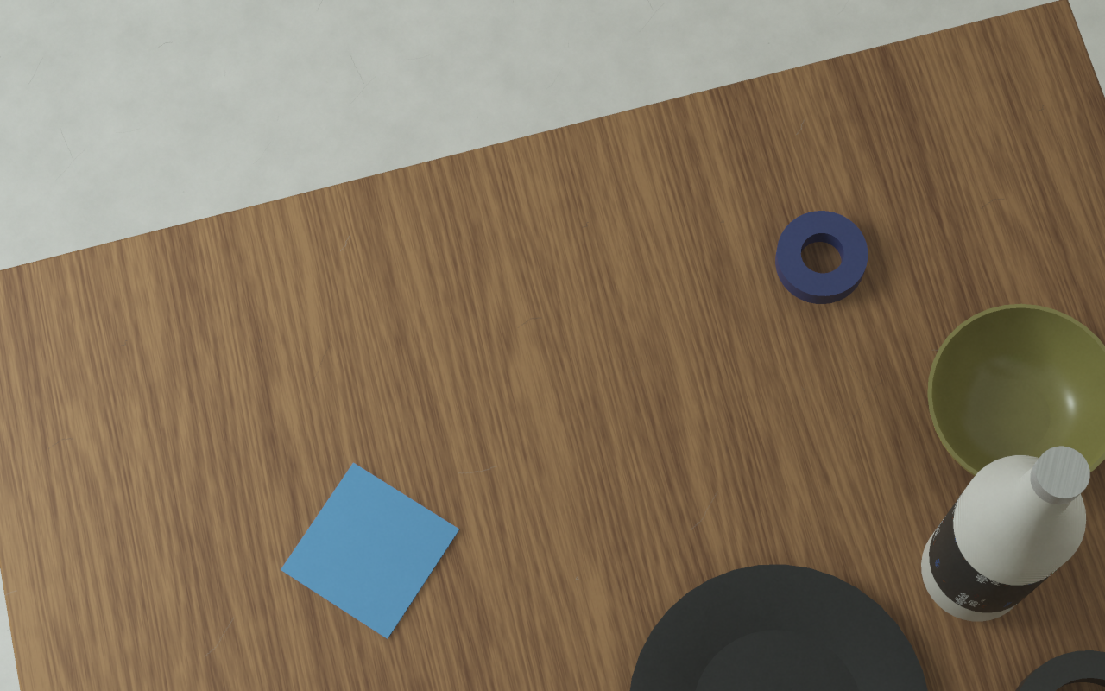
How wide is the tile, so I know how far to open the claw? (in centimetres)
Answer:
It's about 9.3 cm across.
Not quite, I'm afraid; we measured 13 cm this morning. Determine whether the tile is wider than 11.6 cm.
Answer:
yes
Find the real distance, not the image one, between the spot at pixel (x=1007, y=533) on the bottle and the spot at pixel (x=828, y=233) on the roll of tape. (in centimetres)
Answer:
It comes to 47.7 cm.
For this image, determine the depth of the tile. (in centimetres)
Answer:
That's 189.3 cm.
